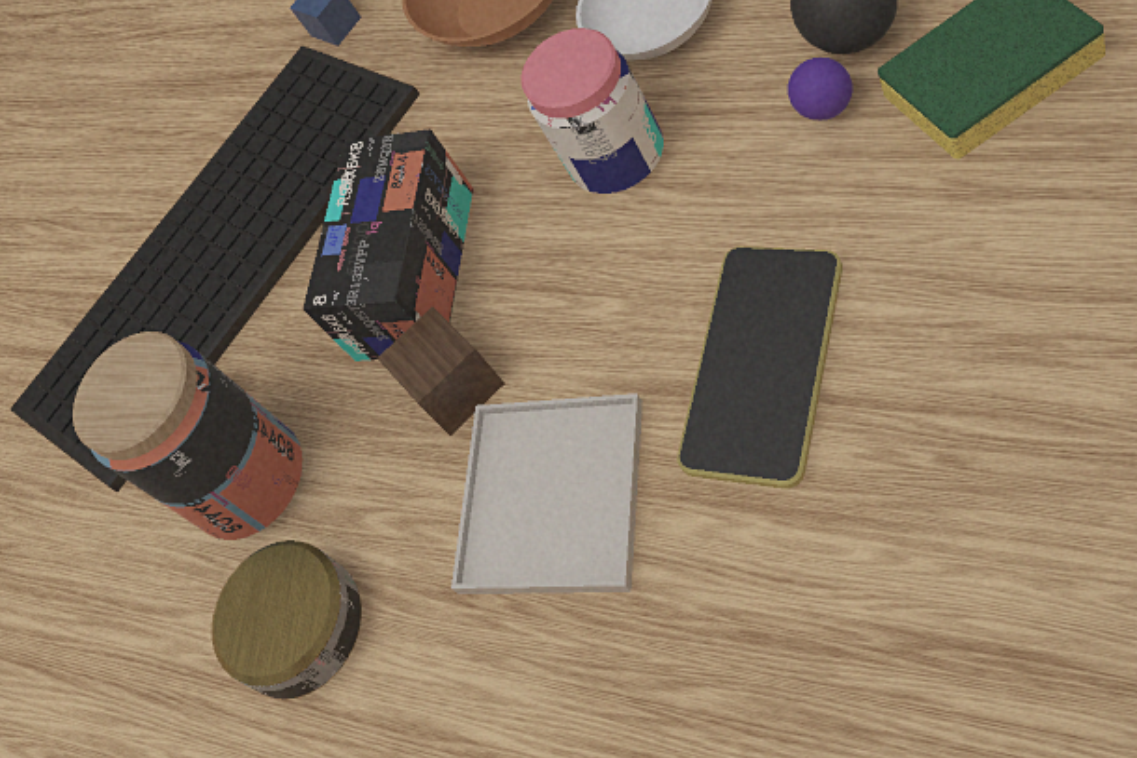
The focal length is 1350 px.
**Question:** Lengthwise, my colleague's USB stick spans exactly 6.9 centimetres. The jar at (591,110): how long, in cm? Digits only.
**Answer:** 11.1

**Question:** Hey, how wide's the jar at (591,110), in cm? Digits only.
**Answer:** 6.5

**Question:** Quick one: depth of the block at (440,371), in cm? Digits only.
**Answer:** 80.8

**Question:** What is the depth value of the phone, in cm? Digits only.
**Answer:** 76.9

